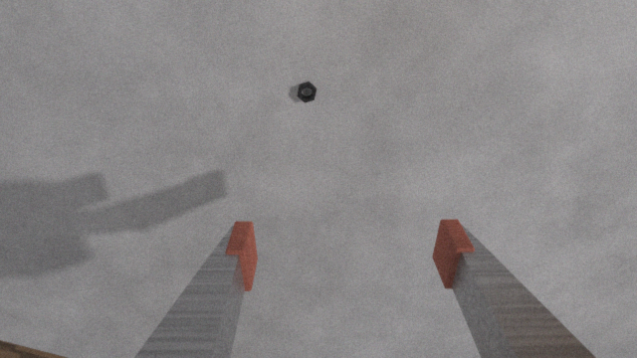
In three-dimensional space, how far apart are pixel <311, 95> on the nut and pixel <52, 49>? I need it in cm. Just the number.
13.5
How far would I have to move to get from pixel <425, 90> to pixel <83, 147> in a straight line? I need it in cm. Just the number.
20.5
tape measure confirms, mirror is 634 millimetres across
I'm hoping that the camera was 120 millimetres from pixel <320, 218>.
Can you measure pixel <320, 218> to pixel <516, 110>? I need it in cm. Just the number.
14.1
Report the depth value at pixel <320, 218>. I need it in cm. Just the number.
24.7
